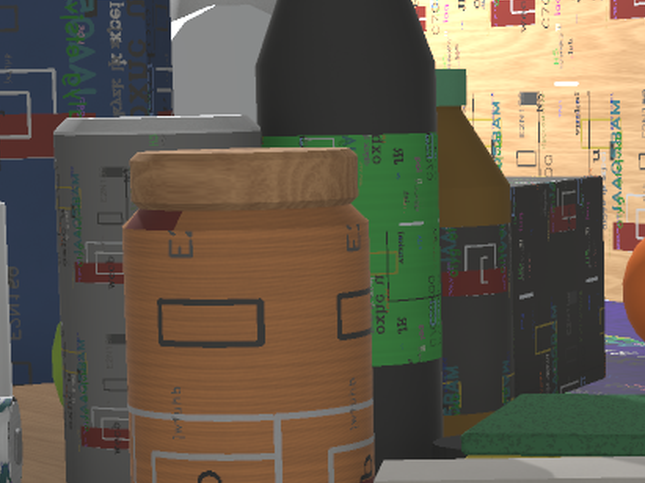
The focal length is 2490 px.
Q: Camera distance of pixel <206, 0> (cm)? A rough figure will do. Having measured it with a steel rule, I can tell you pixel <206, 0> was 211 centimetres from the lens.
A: 211 centimetres.
